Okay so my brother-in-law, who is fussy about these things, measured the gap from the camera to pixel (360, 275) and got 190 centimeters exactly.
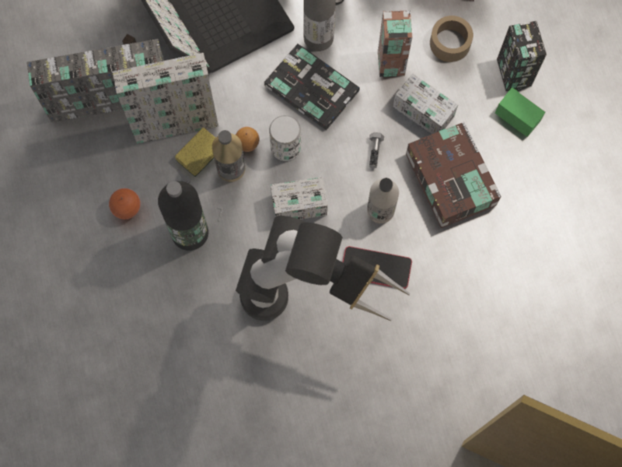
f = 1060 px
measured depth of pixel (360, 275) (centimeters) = 190
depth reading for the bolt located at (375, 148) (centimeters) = 225
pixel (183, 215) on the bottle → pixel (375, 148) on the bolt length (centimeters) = 48
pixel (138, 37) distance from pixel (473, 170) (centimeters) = 80
